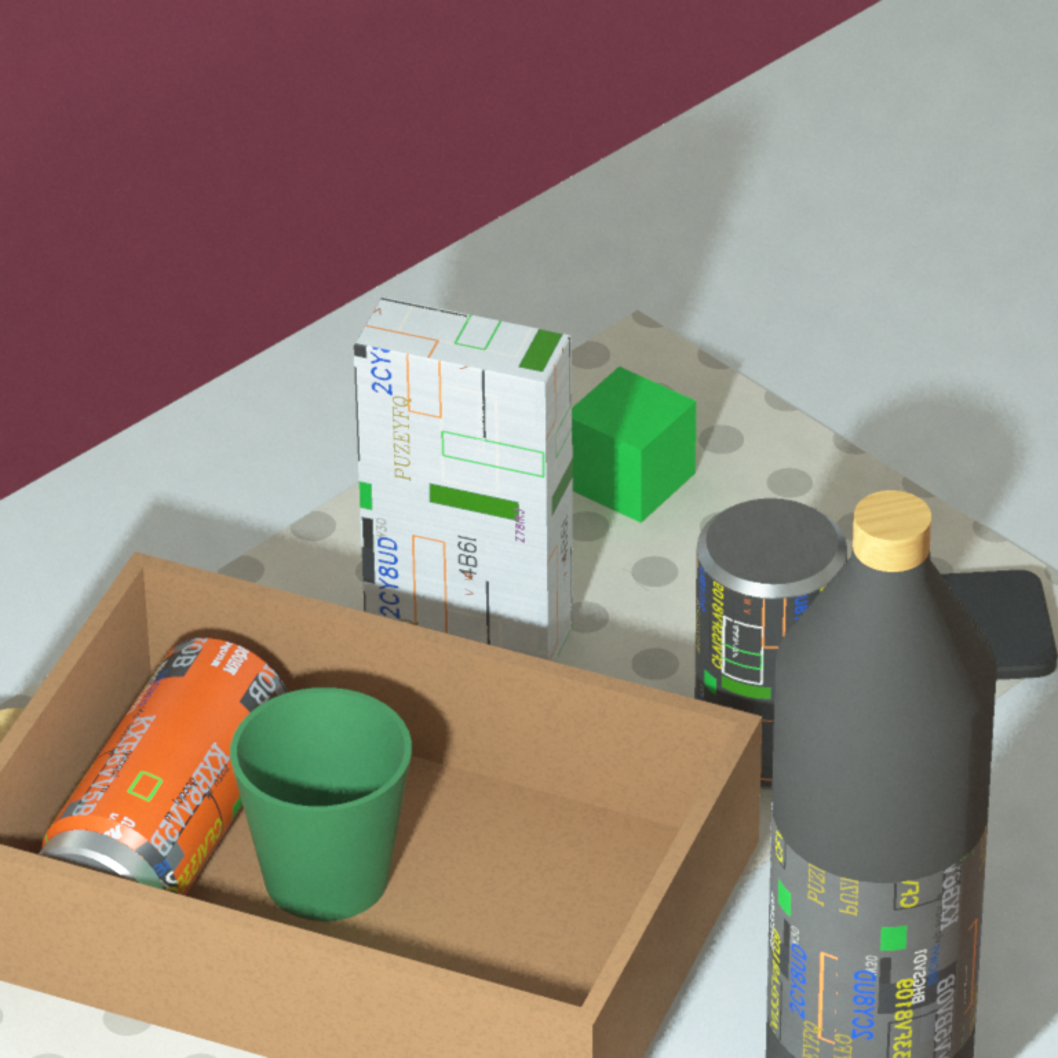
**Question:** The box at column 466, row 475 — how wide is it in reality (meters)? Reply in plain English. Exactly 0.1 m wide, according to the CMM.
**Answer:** 0.1 m wide.

